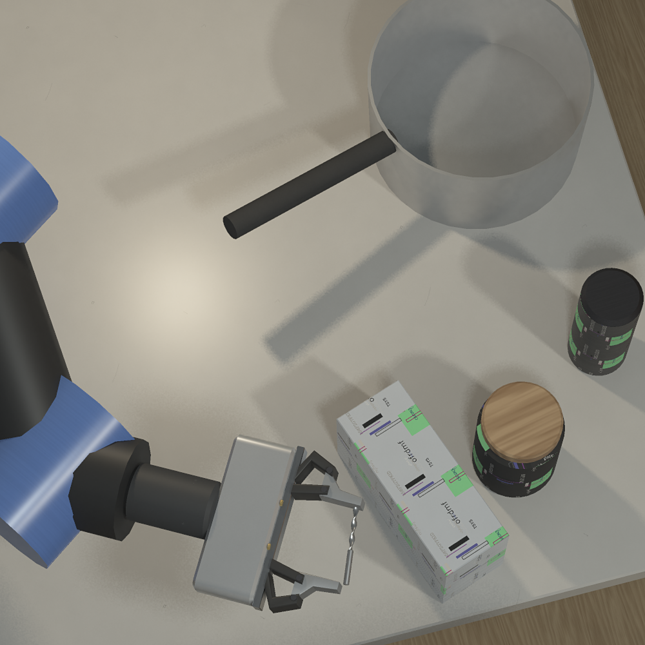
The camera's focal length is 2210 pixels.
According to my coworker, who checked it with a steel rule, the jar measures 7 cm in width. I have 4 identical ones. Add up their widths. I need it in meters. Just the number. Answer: 0.28
